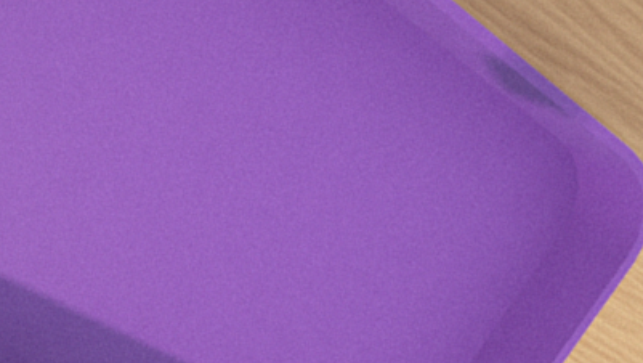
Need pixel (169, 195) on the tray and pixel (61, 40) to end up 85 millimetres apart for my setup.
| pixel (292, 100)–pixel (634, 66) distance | 148 millimetres |
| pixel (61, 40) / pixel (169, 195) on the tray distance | 63 millimetres |
